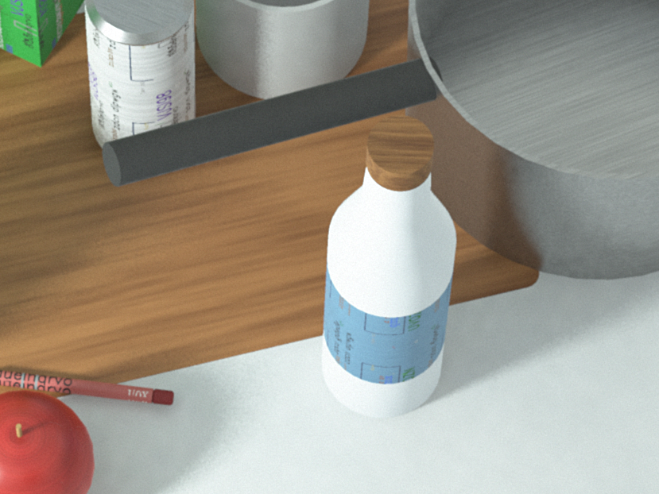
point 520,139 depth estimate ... 6.5 ft
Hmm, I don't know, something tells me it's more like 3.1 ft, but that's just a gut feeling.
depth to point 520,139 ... 6.5 ft
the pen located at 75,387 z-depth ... 6.2 ft
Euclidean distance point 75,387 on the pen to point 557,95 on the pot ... 1 ft
